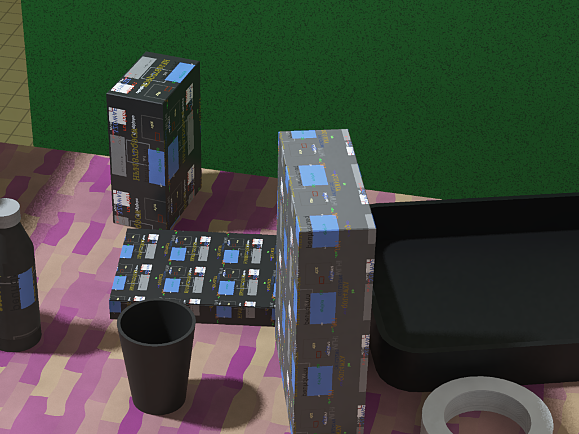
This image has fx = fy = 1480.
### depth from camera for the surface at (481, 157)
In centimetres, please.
181.4cm

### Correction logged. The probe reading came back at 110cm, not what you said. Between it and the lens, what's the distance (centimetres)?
110cm

